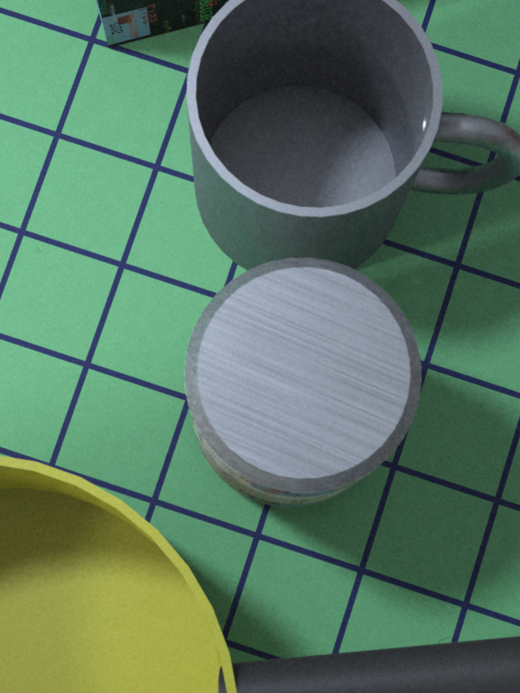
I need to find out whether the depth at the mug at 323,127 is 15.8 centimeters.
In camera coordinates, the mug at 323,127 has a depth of 57 centimeters.
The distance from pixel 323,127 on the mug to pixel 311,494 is 17.2 centimeters.
